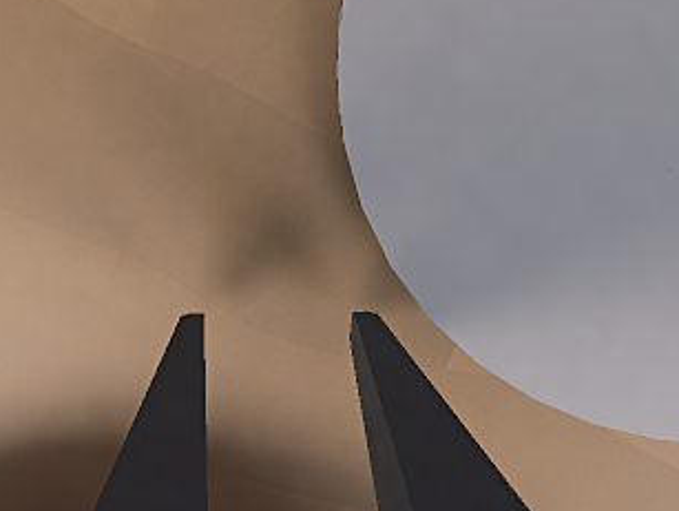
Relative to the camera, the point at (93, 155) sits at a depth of 0.116 m.
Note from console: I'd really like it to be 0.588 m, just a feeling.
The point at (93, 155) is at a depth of 0.116 m.
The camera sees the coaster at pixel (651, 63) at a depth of 0.112 m.
